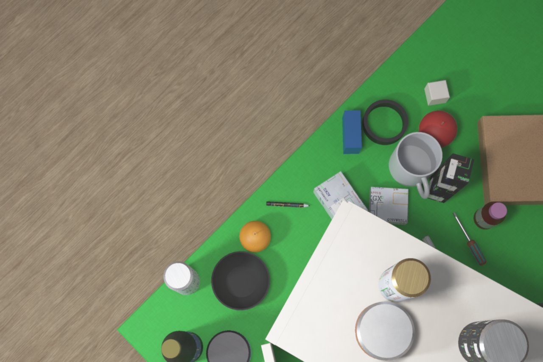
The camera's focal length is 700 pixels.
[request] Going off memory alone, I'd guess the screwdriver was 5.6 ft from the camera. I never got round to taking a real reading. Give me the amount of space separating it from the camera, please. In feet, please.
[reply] About 4.6 ft
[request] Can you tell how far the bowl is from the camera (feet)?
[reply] About 4.6 ft
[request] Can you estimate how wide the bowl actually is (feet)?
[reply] About 0.4 ft
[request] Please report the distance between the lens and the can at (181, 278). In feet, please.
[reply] About 4.2 ft
